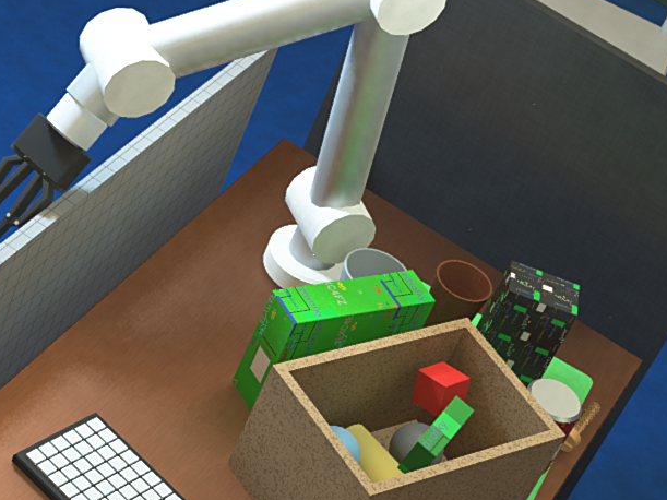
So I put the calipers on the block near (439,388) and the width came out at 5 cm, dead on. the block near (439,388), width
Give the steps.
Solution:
Physical span = 5.0 cm, as given
There's nothing to calculate: the width is 5.0 cm.
